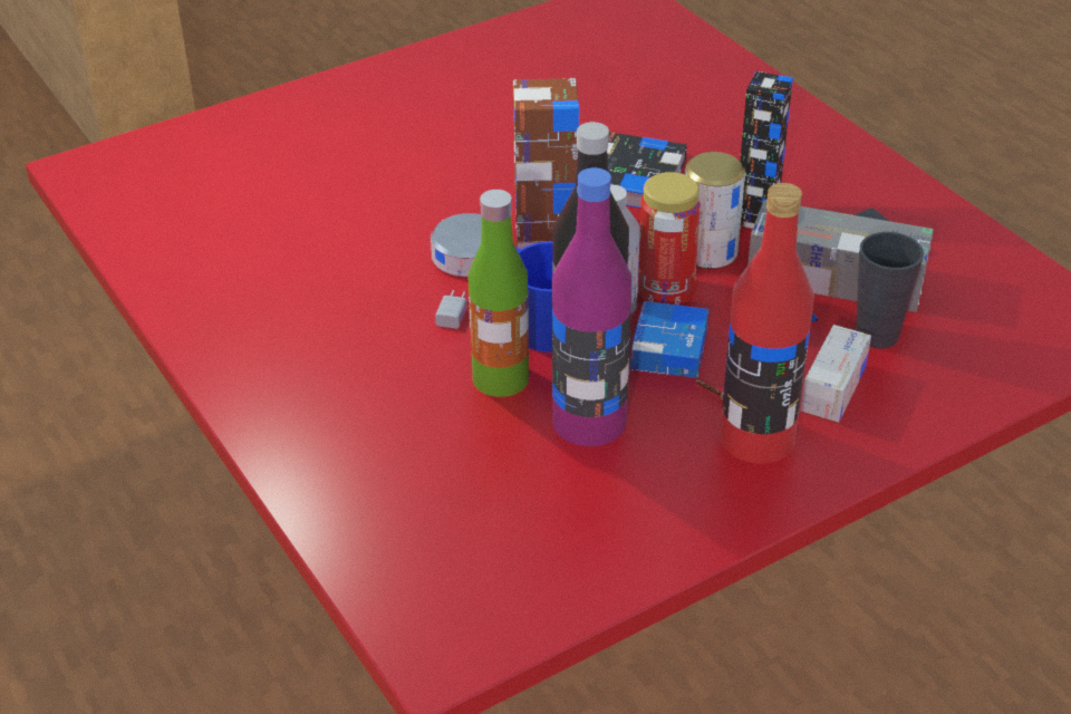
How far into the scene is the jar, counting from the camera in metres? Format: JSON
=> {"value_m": 1.72}
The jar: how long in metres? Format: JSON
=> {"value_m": 0.15}
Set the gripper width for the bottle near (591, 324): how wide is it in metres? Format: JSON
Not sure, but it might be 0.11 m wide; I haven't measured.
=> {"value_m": 0.07}
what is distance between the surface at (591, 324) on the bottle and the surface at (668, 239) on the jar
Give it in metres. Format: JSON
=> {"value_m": 0.24}
